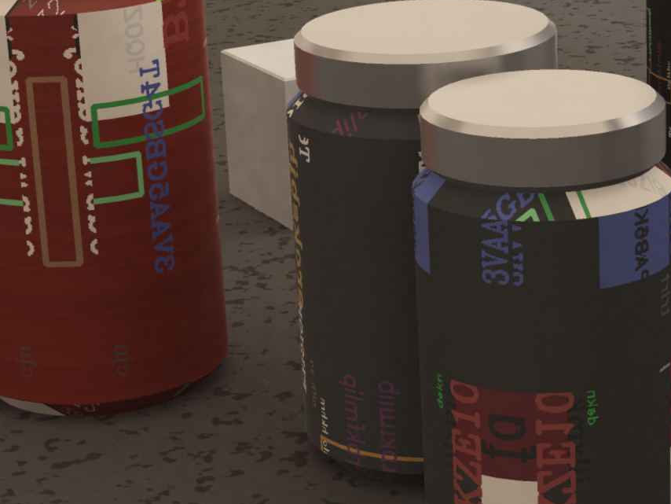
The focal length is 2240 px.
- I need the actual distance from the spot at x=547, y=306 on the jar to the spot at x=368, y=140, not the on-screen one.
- 7.5cm
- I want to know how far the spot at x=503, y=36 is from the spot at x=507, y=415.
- 10.2cm
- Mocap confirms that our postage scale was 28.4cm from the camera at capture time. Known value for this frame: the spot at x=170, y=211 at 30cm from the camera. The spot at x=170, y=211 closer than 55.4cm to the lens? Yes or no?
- Yes
